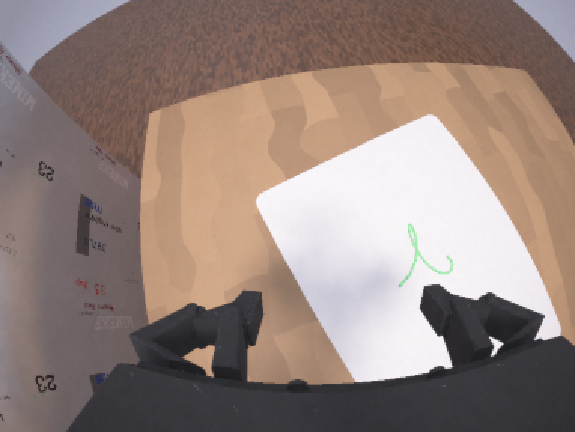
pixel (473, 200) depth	28 centimetres
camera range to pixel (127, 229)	50 centimetres
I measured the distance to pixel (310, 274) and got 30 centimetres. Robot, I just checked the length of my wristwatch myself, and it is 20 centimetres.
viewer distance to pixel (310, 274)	30 centimetres
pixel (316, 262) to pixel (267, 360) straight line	13 centimetres
